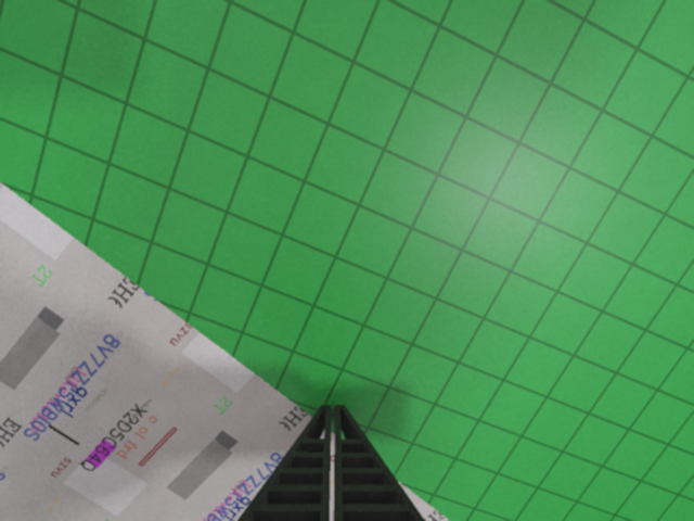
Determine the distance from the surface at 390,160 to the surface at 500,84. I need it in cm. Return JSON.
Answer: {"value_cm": 3.5}
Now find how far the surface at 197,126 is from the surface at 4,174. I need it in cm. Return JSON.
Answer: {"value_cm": 5.4}
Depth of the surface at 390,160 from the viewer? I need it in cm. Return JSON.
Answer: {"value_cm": 12.2}
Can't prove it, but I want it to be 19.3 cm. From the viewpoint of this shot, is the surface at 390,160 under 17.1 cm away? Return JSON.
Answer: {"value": true}
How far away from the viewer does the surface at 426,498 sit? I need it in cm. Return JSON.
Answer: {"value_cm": 15.6}
